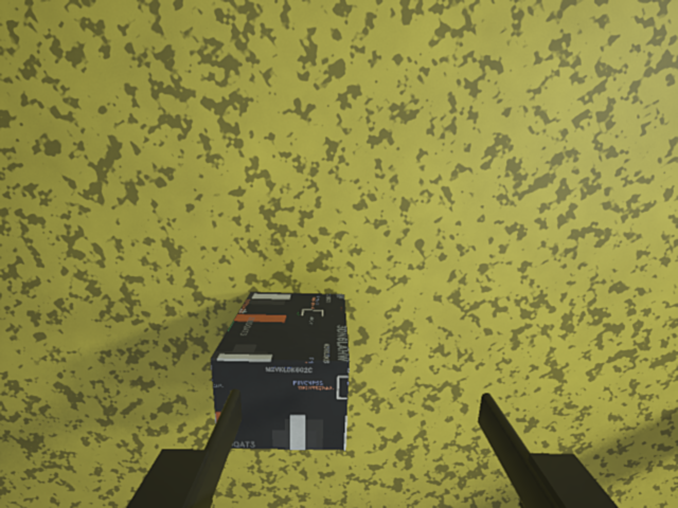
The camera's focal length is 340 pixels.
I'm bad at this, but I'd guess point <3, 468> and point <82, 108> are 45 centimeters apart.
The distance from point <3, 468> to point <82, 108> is 35.4 centimeters.
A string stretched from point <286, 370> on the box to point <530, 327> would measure 22.2 centimeters.
